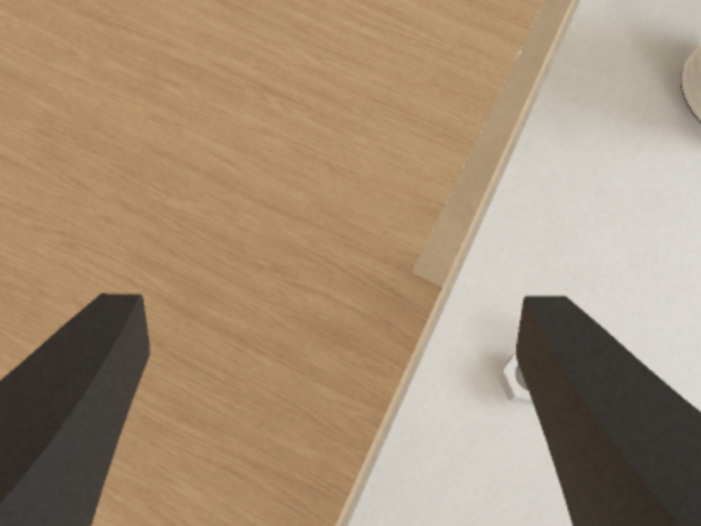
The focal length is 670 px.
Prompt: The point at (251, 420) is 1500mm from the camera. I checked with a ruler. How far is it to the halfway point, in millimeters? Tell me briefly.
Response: Going by the figure you gave, it's 750mm.

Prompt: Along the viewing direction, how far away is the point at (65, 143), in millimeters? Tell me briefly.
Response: The camera is 1696mm from the point at (65, 143).

